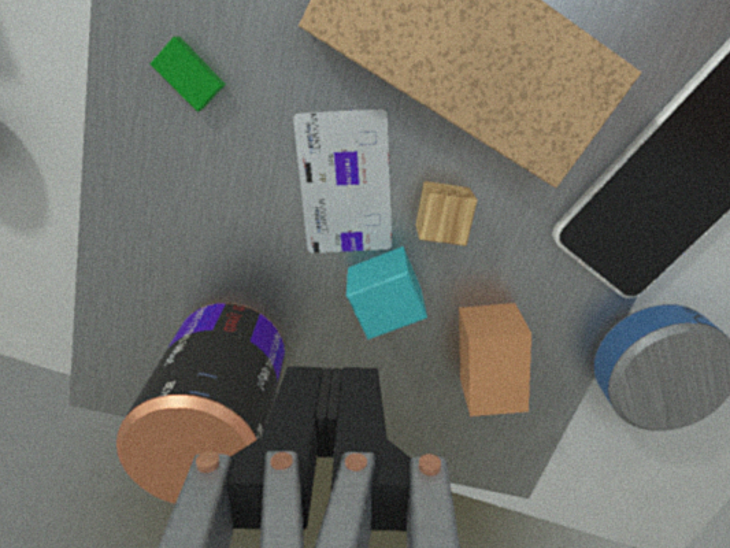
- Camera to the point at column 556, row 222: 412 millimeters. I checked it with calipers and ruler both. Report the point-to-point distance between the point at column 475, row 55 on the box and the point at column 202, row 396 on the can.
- 258 millimeters
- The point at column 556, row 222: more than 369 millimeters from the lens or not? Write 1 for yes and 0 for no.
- 1
